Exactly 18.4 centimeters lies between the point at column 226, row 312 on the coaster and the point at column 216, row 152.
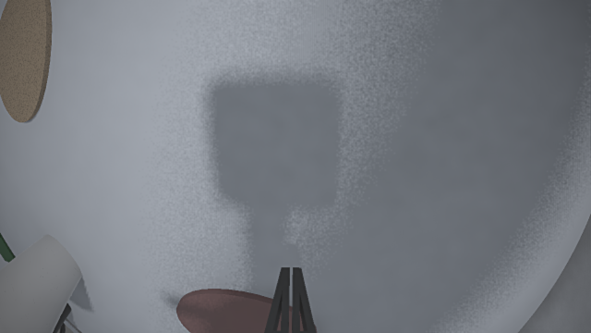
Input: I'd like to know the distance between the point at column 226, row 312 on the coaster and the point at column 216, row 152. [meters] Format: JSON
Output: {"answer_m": 0.184}
